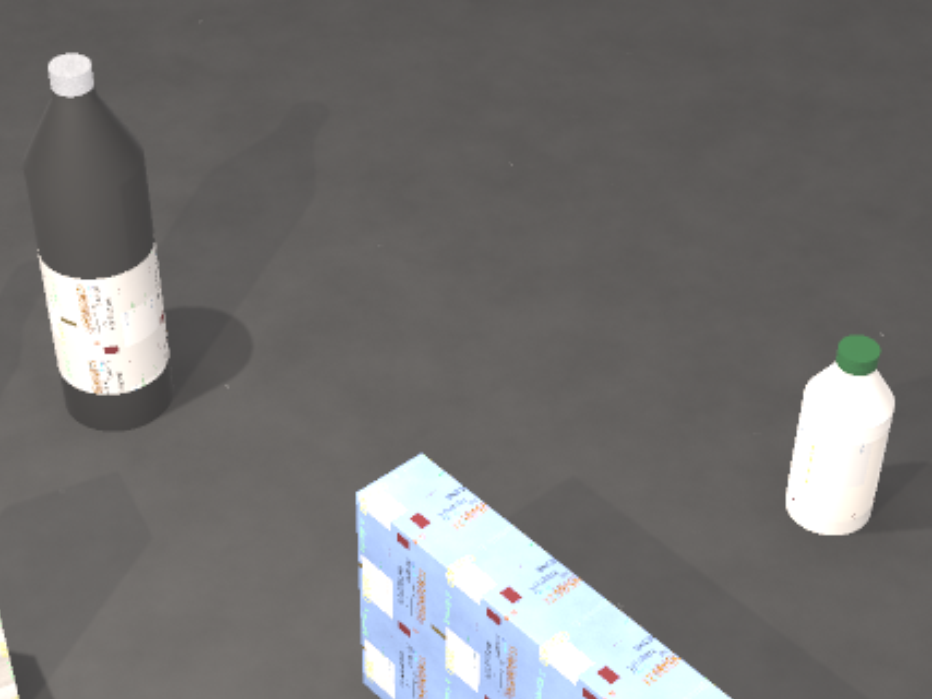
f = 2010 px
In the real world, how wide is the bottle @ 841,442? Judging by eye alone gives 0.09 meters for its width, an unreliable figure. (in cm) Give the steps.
Distance ≈ 147.2 cm
Opposite edges: (799, 425), (884, 444)
Size in the image = sqrt((884 - 799)^2 + (444 - 425)^2) = 87 px
Actual size = distance * size in the image / focal length = 147.2 * 87 / 2010 = 6.4 cm
